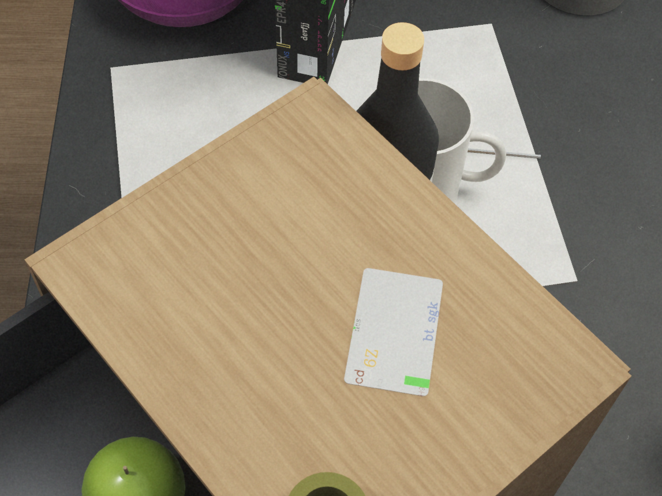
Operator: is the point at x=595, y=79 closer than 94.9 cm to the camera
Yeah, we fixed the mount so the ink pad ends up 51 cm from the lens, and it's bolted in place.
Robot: no
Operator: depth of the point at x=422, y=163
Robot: 83.1 cm
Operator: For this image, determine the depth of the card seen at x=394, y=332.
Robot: 68.9 cm
